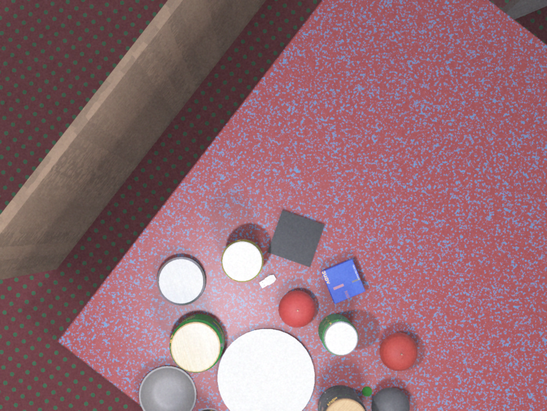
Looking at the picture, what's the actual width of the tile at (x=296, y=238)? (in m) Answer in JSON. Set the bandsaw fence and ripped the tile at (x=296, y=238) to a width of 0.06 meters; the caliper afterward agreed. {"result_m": 0.06}
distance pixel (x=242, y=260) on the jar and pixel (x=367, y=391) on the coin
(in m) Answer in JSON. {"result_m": 0.26}
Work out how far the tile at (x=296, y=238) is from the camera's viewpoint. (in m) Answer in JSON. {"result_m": 1.4}
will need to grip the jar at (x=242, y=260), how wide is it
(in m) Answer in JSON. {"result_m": 0.05}
